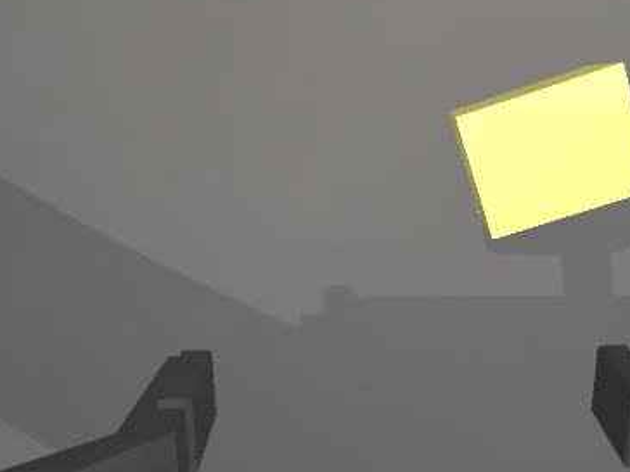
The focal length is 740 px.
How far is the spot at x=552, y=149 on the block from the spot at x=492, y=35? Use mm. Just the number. 53
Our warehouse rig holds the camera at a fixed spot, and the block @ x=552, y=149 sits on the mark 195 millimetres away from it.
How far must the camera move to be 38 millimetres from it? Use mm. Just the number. 157
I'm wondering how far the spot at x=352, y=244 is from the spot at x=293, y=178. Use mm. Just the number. 29
